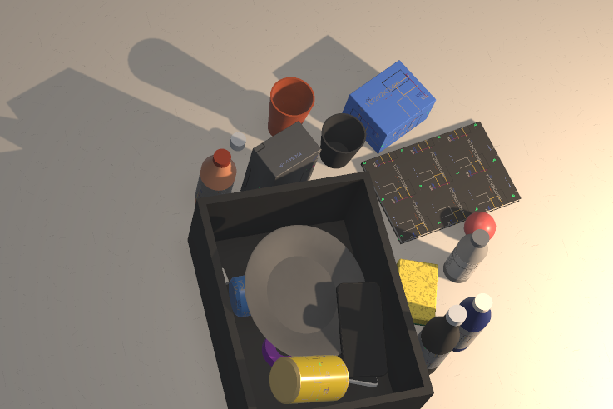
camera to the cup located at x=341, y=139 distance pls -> 248 cm.
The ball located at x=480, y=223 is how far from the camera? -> 241 cm.
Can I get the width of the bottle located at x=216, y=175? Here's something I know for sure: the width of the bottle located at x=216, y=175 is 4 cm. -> 4 cm.
